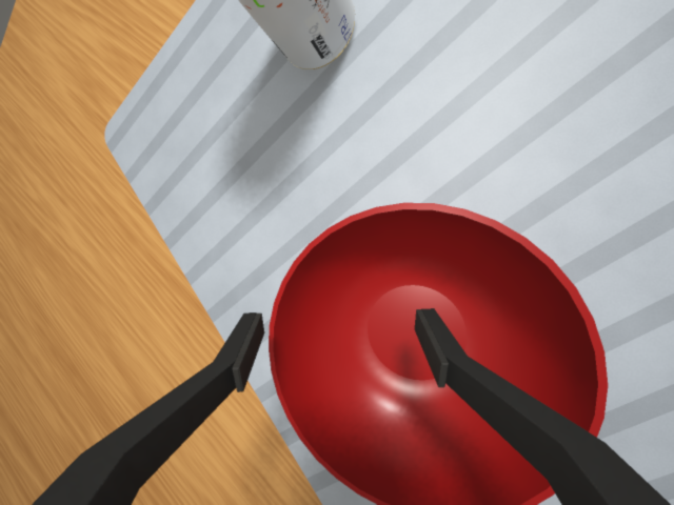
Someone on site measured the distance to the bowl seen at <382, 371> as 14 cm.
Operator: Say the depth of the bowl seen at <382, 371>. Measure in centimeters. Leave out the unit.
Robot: 14
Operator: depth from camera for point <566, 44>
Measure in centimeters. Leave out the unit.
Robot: 11.3
